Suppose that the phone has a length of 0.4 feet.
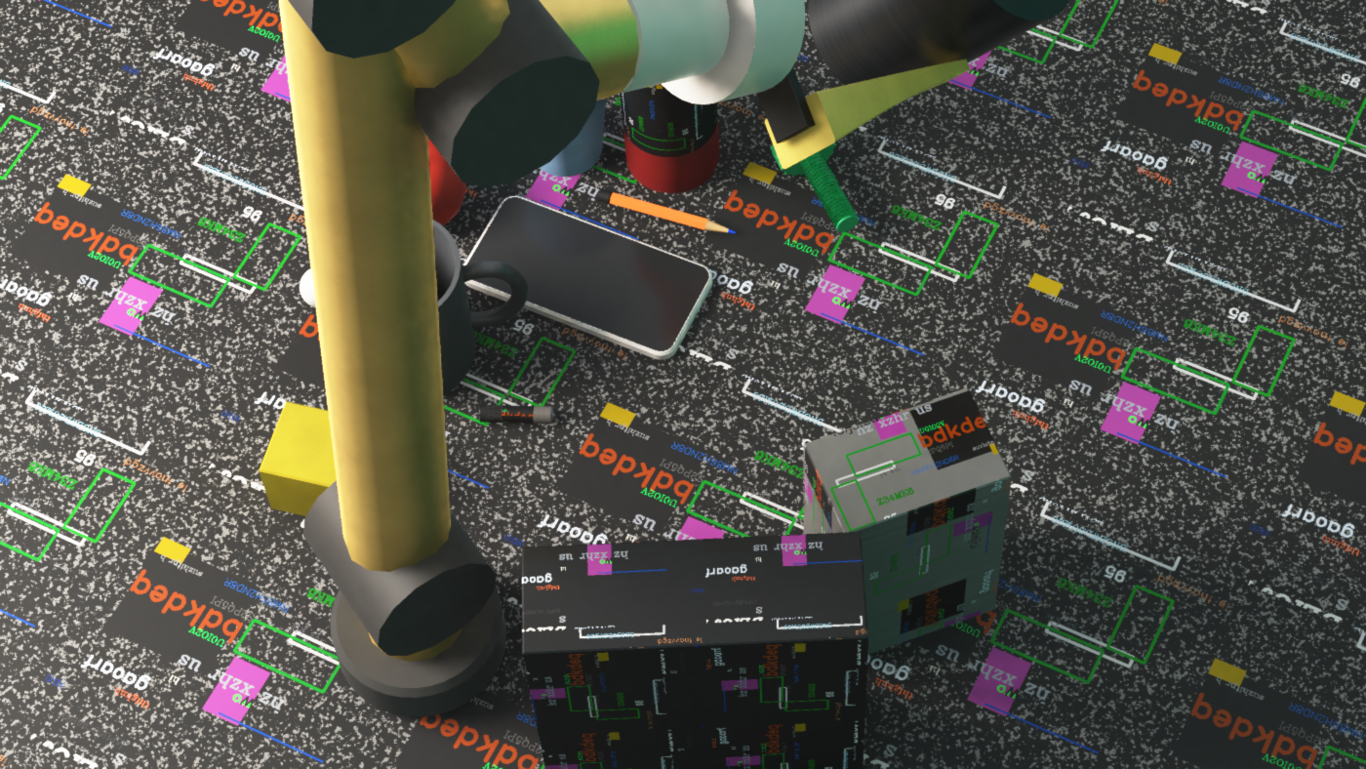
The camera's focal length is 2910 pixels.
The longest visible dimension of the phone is 0.4 feet.
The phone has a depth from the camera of 4.9 feet.
